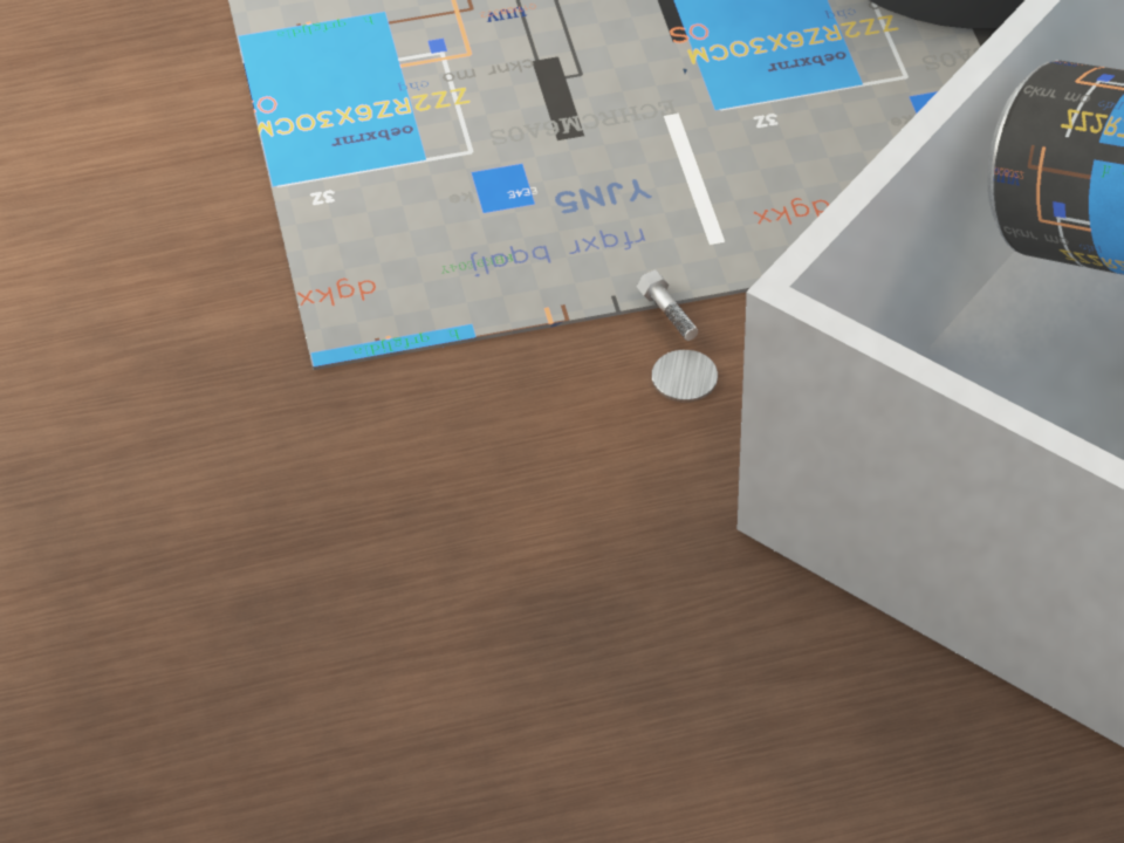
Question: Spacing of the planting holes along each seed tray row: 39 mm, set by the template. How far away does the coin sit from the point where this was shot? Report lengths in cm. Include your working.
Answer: Physical size ≈ 2.3 cm
Edges: (652, 376), (717, 376)
Apparent size = 717 - 652 = 65 px
Focal length ≈ 2990 px
Depth = focal length × physical size / apparent size = 2990 × 2.3 / 65 = 105.8 cm
